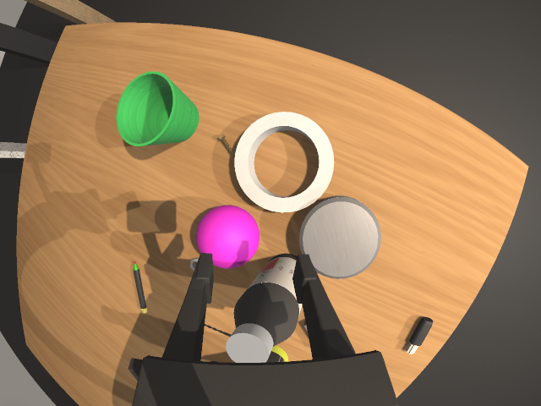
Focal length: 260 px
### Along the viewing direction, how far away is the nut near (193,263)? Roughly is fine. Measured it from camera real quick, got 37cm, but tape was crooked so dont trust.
32cm

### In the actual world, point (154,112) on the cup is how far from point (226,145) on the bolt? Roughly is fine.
11cm

